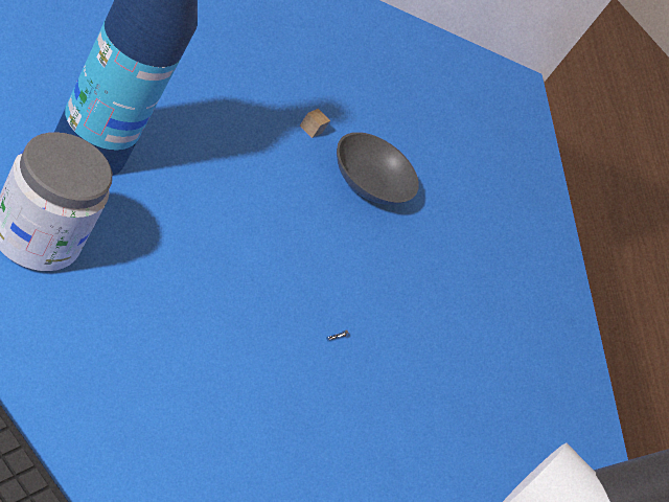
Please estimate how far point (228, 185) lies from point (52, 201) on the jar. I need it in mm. 288mm
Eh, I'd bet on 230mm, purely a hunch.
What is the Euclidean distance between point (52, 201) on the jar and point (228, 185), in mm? 288mm
